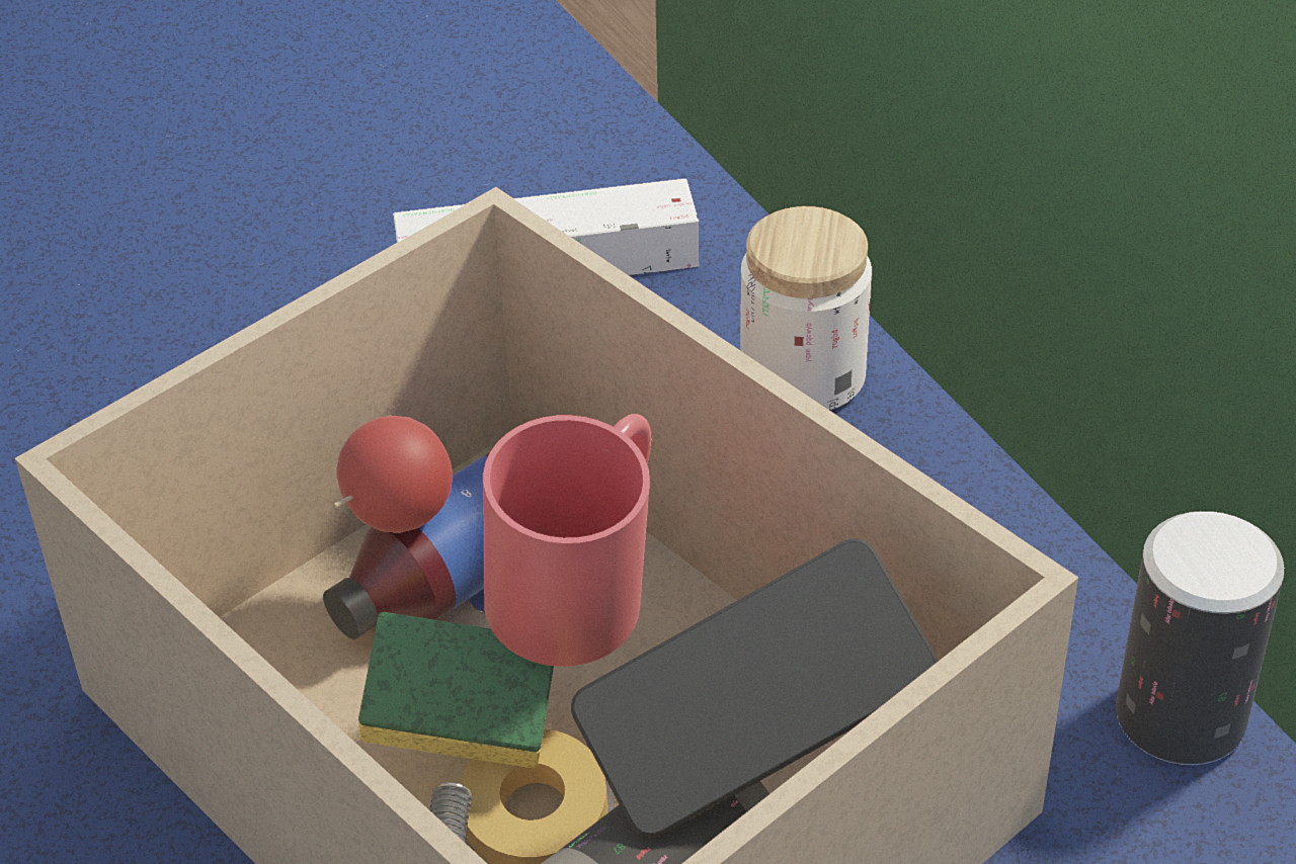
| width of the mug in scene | 0.075 metres |
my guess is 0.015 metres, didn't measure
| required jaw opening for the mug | 0.075 metres |
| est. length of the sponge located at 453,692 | 0.088 metres |
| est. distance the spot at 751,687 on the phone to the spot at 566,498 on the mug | 0.148 metres |
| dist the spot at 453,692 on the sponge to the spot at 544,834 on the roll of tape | 0.081 metres |
